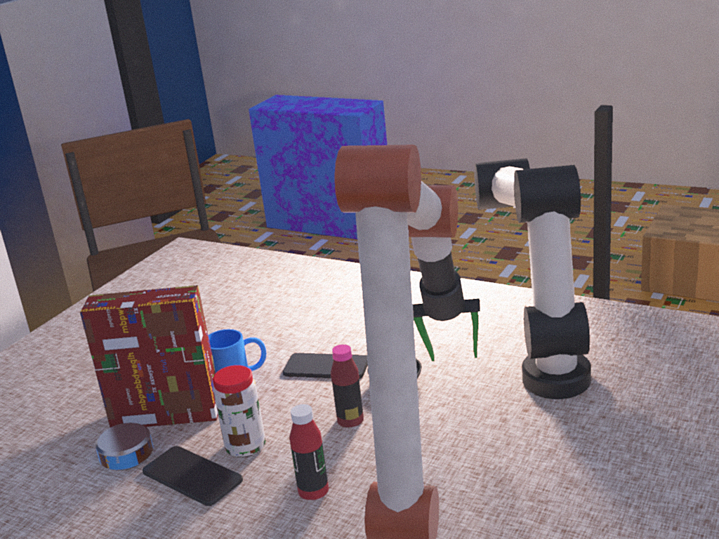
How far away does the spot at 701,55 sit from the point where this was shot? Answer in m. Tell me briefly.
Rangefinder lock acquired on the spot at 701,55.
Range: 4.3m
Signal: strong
The stated value is 4.3m.
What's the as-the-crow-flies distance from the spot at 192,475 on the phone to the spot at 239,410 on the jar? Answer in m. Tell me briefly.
I get 0.13m.
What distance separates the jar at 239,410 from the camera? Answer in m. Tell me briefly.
That's 1.48m.
